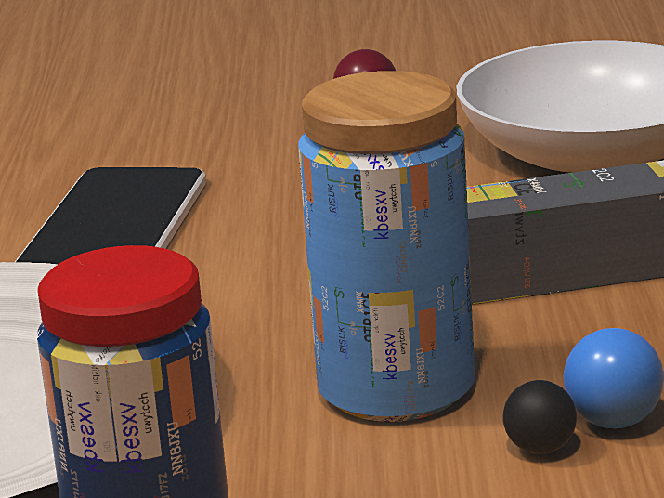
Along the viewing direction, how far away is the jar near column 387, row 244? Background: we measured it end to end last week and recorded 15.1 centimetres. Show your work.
True size: about 15.1 cm (as stated)
Edges: (375, 72), (403, 420)
Apparent size = sqrt((403 - 375)^2 + (420 - 72)^2) = 349 px
Focal length: about 2030 px
Depth = focal length * true size / apparent size = 2030 * 15.1 / 349 = 87.8 cm
